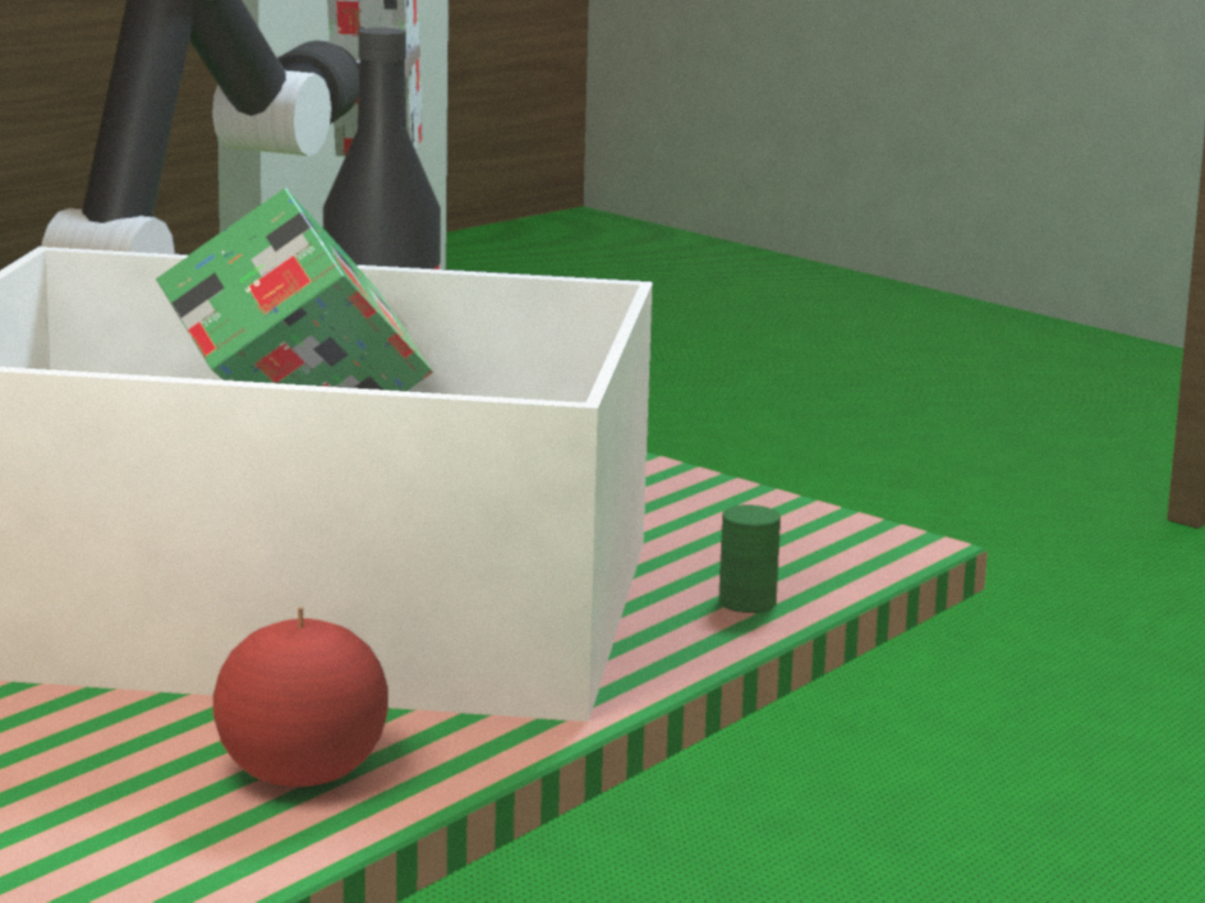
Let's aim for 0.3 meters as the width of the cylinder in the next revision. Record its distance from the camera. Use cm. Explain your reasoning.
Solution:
True size ≈ 3.3 cm
Edge pixels: (721, 557), (779, 560)
Apparent size = √((779 − 721)² + (560 − 557)²) = 58 px
Focal length ≈ 2300 px
Depth = focal length × true size ÷ apparent size = 2300 × 3.3 ÷ 58 = 130.9 cm
